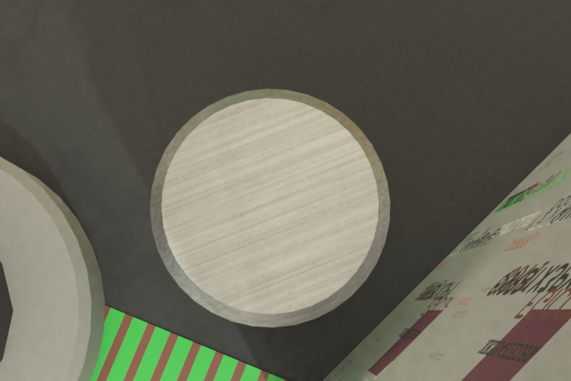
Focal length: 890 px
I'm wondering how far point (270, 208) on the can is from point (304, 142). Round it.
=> Around 1 inch.
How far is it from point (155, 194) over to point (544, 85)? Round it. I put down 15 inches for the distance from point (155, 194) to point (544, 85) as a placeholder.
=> approx 8 inches
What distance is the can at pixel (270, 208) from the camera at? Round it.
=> It's about 11 inches away.
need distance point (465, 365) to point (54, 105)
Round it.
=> roughly 10 inches
